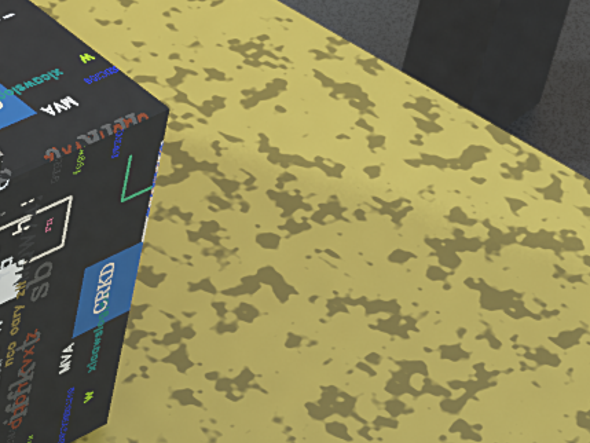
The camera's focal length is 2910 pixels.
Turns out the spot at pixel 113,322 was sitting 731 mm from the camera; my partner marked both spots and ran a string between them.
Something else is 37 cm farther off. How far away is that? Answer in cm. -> That would be 110.1 cm.
